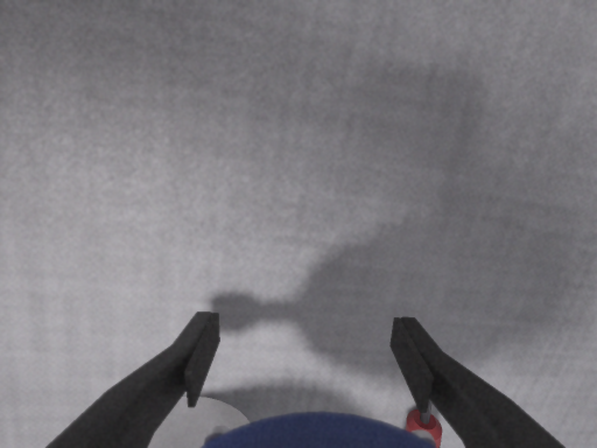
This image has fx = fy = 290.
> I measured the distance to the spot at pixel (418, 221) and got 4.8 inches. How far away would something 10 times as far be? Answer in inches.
48 inches.
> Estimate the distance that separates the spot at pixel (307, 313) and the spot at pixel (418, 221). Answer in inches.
2.4 inches.
